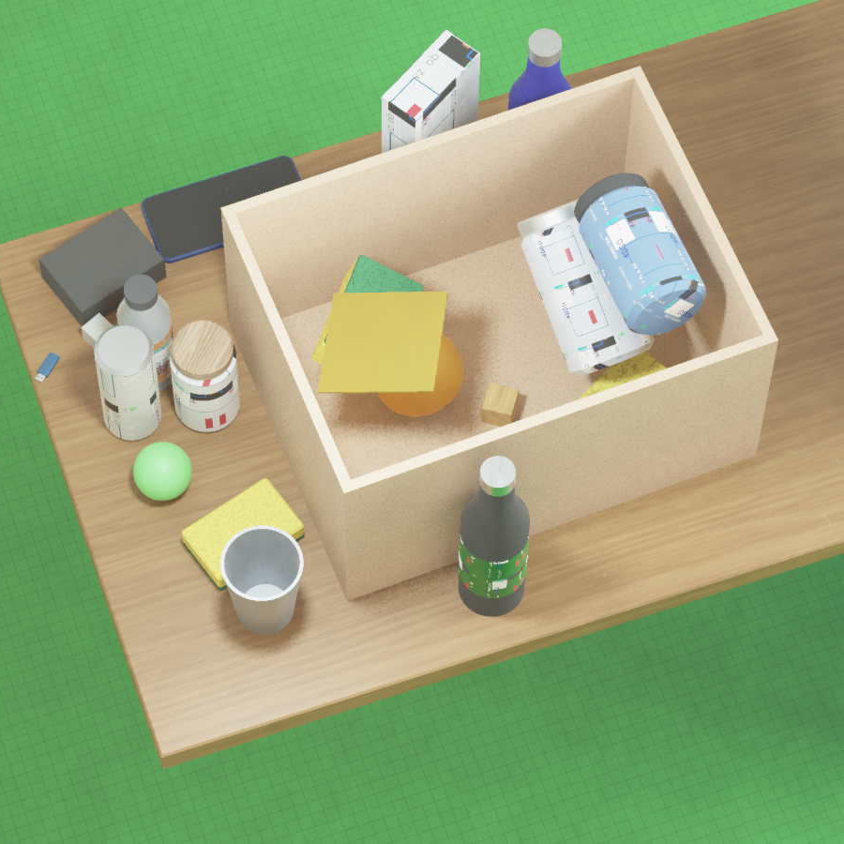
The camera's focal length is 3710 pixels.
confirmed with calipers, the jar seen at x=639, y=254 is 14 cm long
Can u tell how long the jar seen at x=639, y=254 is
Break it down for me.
True size ≈ 14.0 cm (from the question)
There's nothing to calculate: the length is 14.0 cm.
